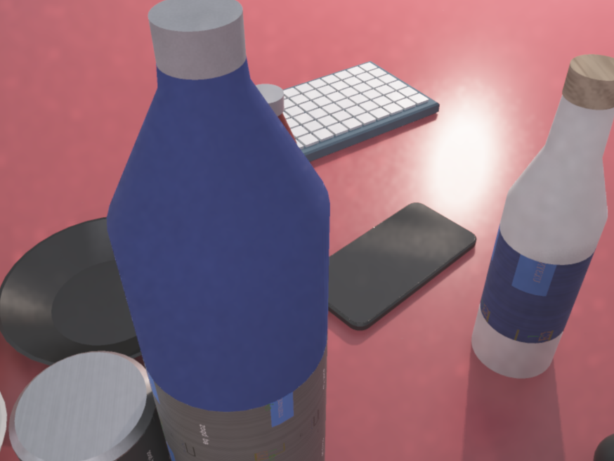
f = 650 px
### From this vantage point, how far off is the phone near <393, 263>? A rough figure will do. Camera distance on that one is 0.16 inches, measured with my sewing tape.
I think there's been a mix-up: it looks like 22 inches, not 0.16 inches.

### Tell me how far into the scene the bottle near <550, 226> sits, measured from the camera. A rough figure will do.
15 inches.

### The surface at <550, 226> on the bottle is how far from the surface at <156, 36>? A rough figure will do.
11 inches.

